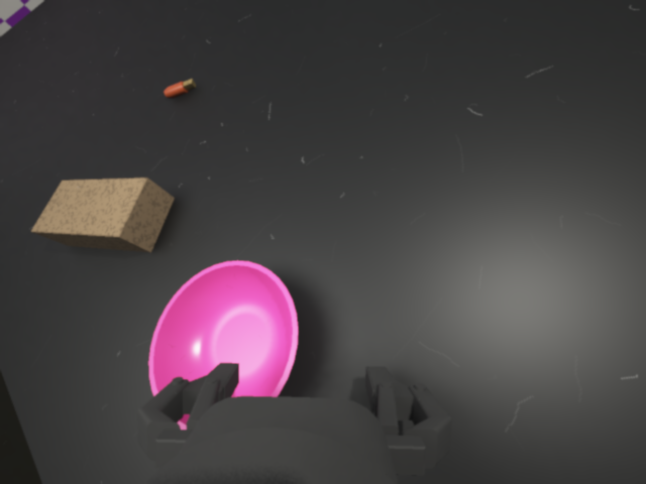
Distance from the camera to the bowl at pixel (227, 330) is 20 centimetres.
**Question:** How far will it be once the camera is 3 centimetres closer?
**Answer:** 17 centimetres

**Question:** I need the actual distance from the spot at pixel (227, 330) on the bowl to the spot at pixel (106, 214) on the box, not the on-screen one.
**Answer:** 14.7 centimetres

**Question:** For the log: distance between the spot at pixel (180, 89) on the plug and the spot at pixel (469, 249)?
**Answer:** 35.2 centimetres

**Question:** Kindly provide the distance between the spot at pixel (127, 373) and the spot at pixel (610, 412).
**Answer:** 28.4 centimetres

